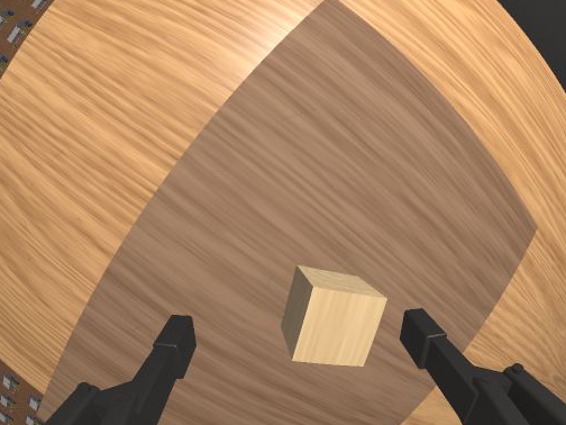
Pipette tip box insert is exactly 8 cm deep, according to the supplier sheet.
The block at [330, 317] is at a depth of 15 cm.
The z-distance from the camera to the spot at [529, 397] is 6 cm.
